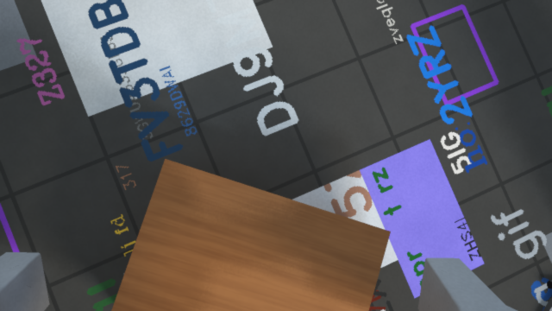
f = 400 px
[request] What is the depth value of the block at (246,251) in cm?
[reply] 10.6 cm.
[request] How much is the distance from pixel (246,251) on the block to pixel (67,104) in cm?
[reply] 8.3 cm.
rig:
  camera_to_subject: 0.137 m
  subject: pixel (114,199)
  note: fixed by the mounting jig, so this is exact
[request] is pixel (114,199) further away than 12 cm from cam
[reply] Yes.
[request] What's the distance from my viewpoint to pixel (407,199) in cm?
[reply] 14.9 cm.
